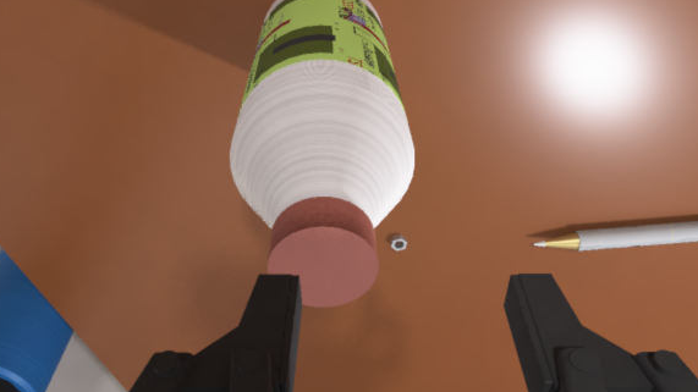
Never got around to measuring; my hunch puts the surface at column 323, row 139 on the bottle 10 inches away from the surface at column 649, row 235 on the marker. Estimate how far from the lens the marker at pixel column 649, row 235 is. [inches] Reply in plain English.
It's about 14 inches away.
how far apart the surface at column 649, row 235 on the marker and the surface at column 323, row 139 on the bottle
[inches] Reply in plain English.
Approximately 11.3 inches.
